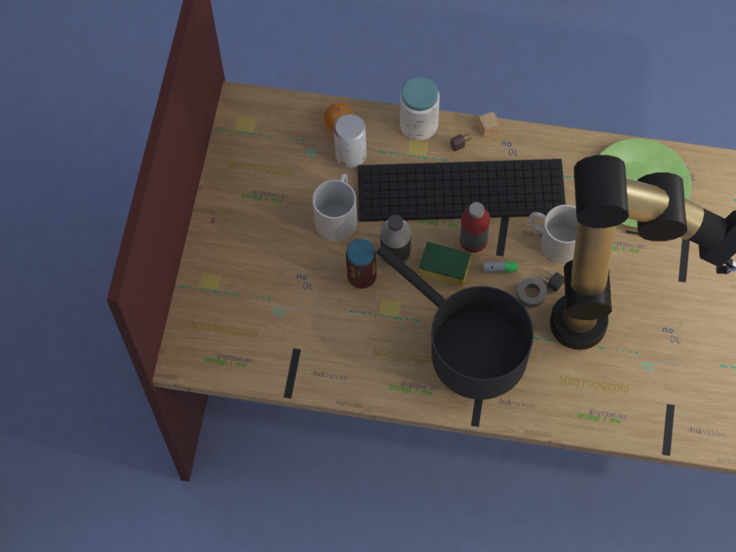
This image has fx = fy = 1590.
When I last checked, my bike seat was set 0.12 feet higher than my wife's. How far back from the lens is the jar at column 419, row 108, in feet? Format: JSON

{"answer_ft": 10.8}

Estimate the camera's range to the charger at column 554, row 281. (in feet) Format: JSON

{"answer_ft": 10.6}

